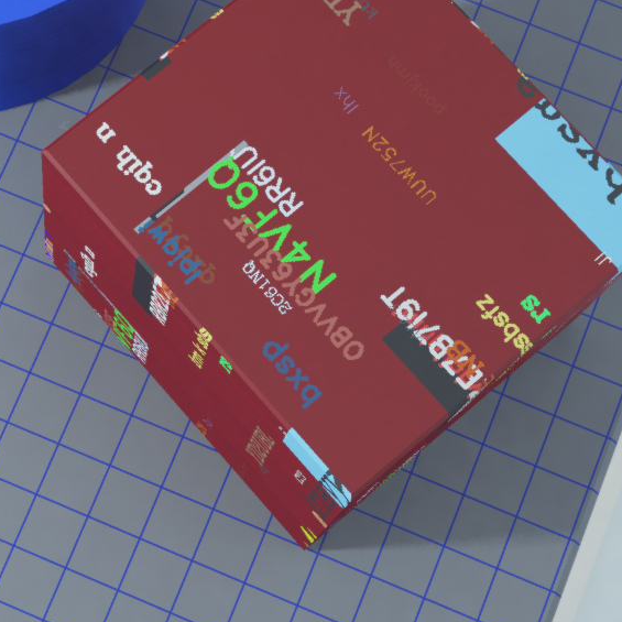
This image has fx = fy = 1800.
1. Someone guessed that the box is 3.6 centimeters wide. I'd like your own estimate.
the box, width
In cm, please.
about 10.3 centimeters
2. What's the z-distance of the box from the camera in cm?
about 34.9 centimeters
